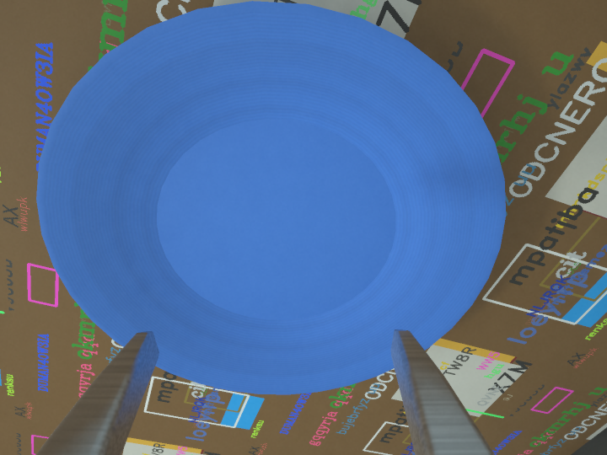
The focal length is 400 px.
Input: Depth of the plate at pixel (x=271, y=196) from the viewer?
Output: about 19.5 cm
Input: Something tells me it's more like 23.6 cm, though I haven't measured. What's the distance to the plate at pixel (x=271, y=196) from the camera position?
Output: about 19.5 cm
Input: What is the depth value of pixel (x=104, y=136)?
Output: about 16.4 cm
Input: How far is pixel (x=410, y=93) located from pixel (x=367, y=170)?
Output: about 4.3 cm
